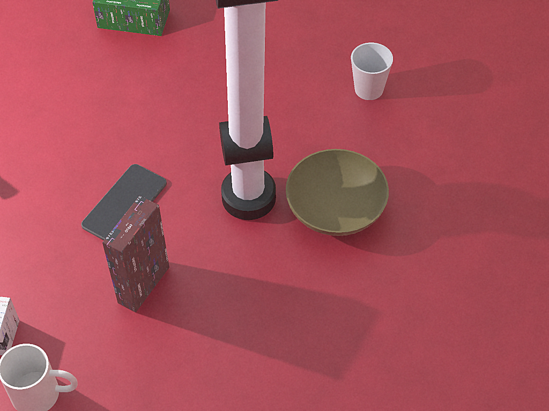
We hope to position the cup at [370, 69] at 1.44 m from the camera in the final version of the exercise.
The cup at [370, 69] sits 2.02 m from the camera.
